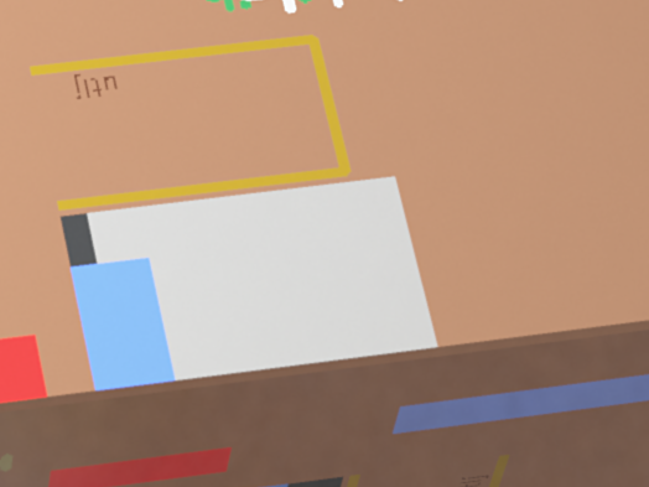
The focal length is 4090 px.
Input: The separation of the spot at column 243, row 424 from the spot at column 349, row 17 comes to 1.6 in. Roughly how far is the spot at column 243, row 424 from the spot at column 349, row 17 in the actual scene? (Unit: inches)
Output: 1.6
